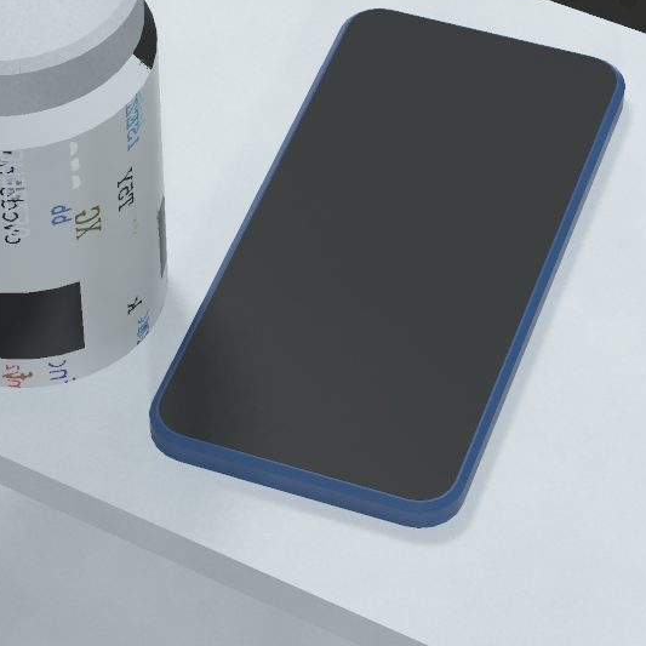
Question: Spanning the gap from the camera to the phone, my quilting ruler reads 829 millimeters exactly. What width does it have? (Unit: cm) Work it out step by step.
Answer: Depth = 82.9 cm (from the question)
Opposite edges: (252, 204), (536, 319)
Size in the image = √((536 − 252)² + (319 − 204)²) = 306 px
Focal length ≈ 3020 px
Actual size = depth × size in the image ÷ focal length = 82.9 × 306 ÷ 3020 = 8.4 cm
